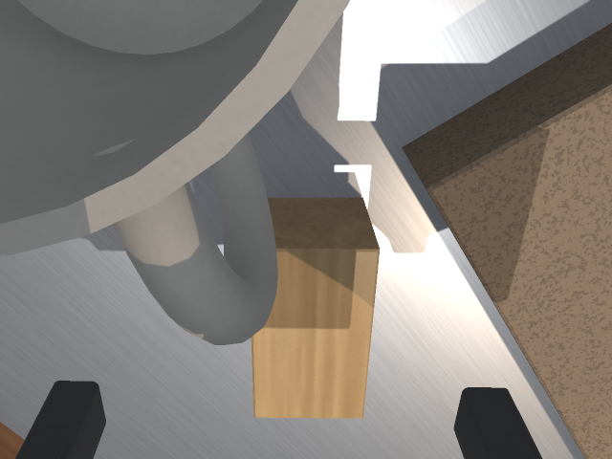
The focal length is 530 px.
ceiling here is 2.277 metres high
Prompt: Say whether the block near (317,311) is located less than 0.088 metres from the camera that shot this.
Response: no

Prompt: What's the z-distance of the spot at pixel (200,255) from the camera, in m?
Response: 0.06 metres

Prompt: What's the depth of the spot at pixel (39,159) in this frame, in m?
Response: 0.058 metres

